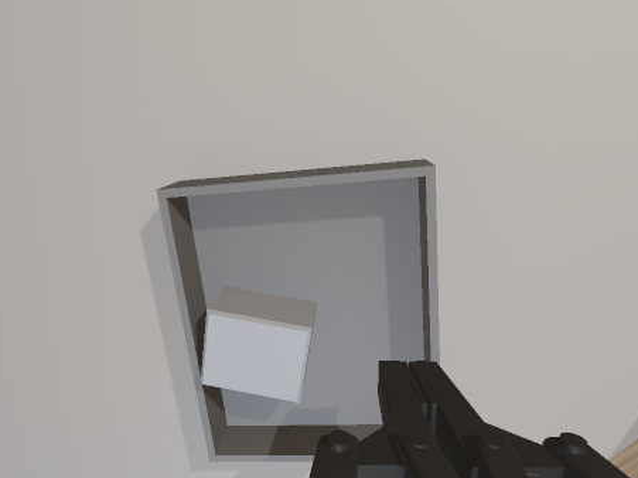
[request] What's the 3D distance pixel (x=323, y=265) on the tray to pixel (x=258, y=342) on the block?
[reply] approx 1.4 inches
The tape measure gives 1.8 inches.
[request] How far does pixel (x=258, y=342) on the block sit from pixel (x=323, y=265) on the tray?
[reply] 1.8 inches, as you mentioned.
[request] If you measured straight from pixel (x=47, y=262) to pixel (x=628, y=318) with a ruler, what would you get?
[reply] It comes to 11.1 inches.
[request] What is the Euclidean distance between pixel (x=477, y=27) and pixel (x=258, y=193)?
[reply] Straight line: 4.4 inches.
